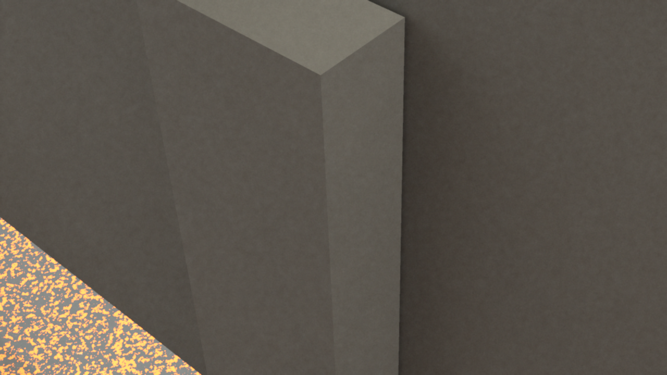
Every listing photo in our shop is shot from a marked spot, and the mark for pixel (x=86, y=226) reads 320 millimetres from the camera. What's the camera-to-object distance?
320 millimetres
